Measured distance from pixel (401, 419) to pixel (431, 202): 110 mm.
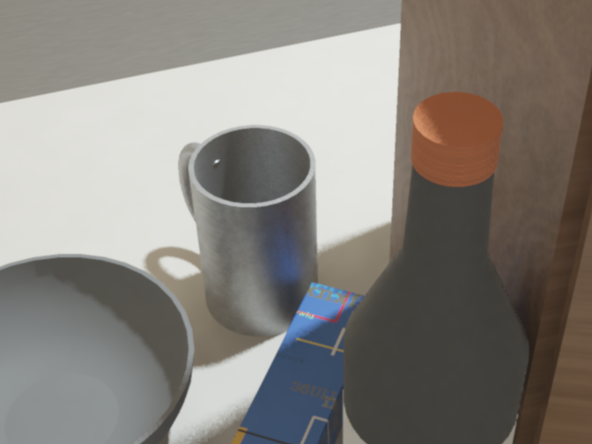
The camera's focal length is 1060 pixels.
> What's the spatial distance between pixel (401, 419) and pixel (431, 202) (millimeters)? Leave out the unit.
110
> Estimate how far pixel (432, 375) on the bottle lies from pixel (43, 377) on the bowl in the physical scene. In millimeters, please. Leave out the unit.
376
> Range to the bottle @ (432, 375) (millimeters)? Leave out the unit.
452
